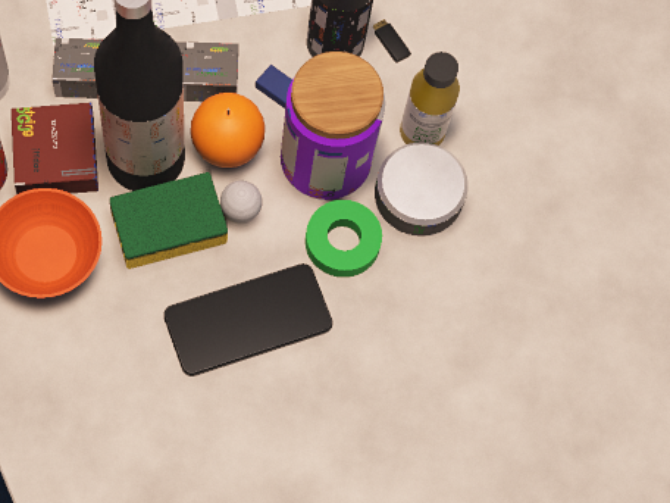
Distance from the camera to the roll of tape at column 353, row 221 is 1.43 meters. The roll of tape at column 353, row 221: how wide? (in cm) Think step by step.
Distance ≈ 143.0 cm (as stated)
Edges: (306, 238), (381, 238)
Size in the image = 381 − 306 = 75 px
Focal length ≈ 1530 px
Physical size = distance × size in the image / focal length = 143.0 × 75 / 1530 = 7.0 cm
